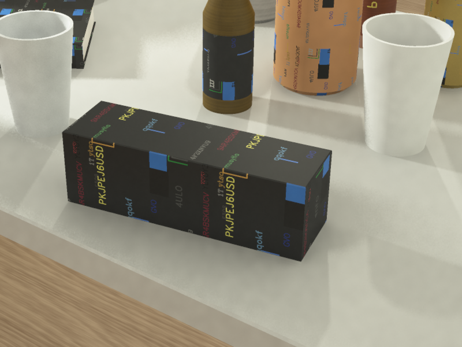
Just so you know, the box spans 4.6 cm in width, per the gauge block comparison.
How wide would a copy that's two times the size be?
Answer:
9.2 cm
